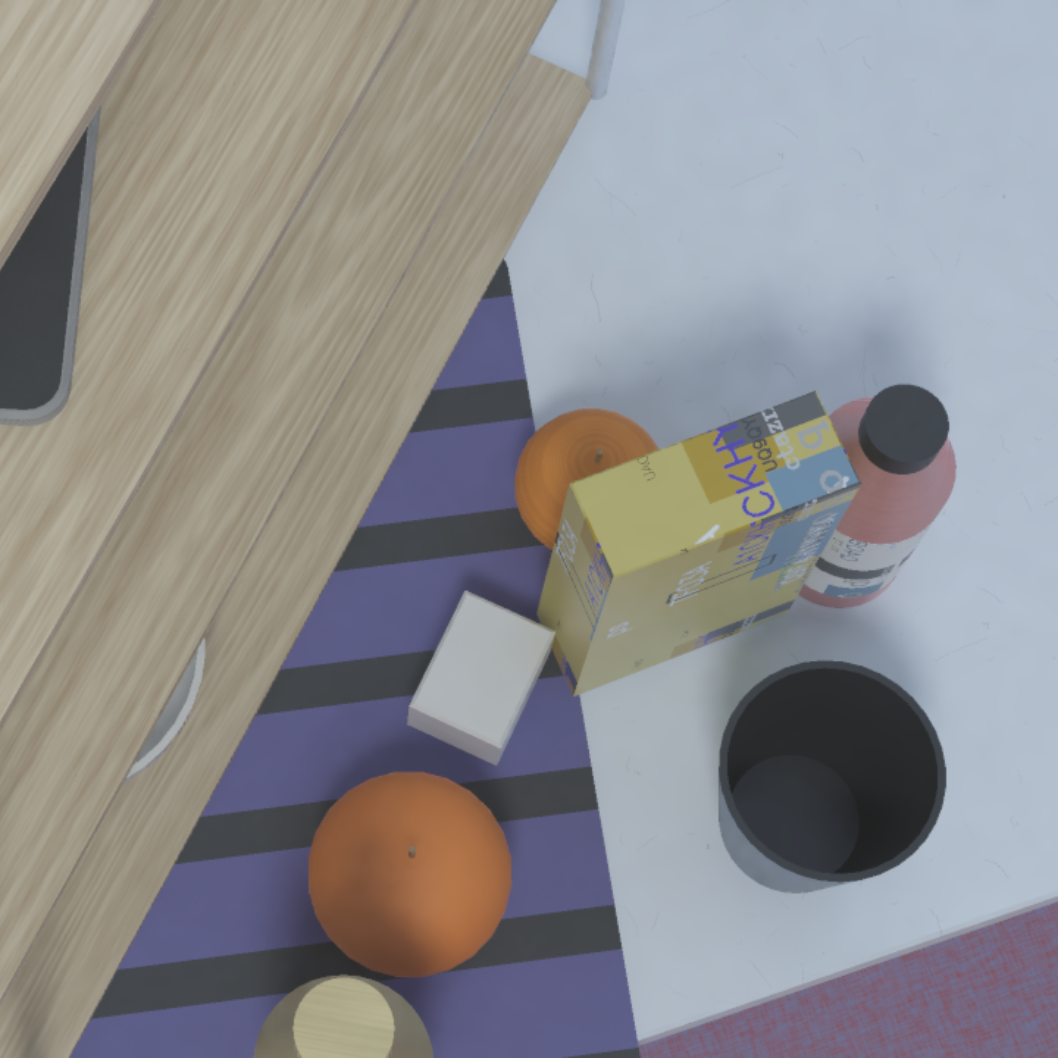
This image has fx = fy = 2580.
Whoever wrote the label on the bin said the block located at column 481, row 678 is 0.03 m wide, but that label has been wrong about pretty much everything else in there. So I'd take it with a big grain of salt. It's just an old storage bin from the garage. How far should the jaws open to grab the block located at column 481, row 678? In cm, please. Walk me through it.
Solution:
Distance from the camera ≈ 100.5 cm
Opposite edges: (434, 655), (526, 698)
Size in the image = √((526 − 434)² + (698 − 655)²) = 102 px
Physical size = distance from the camera × size in the image / focal length = 100.5 × 102 / 2580 = 4.0 cm
